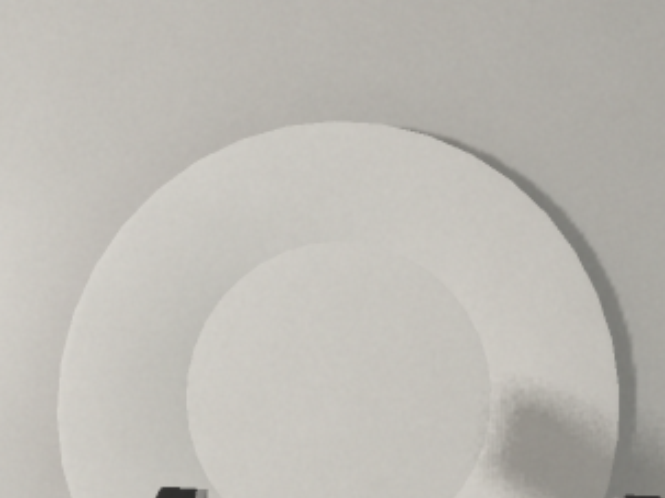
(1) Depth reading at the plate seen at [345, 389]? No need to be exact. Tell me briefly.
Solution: Looks like 0.24 m.
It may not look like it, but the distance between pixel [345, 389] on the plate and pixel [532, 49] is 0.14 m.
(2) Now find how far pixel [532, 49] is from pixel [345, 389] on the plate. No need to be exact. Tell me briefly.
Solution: It comes to 0.14 m.
